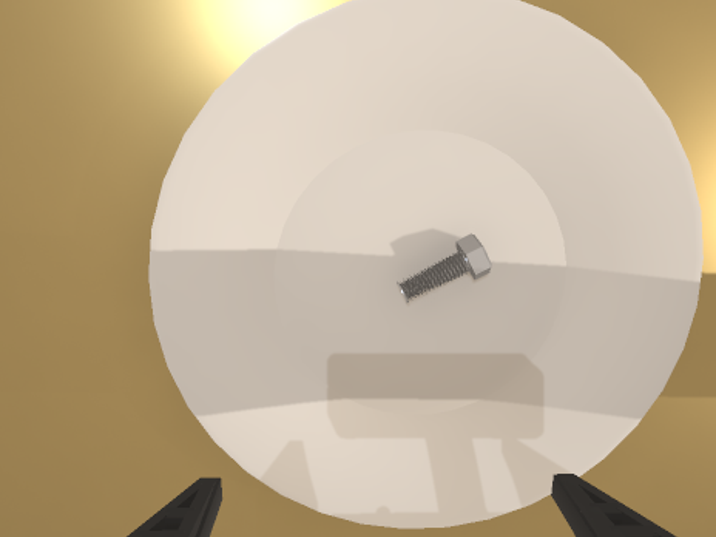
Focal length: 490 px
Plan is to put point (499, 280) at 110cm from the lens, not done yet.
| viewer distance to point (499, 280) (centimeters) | 20.7 |
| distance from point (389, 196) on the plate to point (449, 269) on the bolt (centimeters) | 3.8 |
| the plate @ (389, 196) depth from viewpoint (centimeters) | 19.7 |
